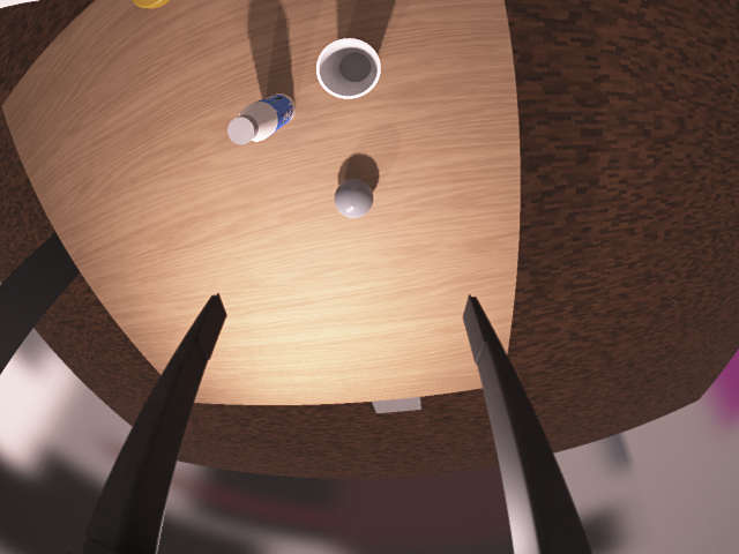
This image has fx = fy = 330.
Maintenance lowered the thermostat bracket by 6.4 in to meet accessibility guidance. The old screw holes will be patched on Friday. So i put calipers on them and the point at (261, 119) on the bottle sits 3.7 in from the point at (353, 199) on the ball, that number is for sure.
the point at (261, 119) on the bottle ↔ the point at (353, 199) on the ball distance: 3.7 in
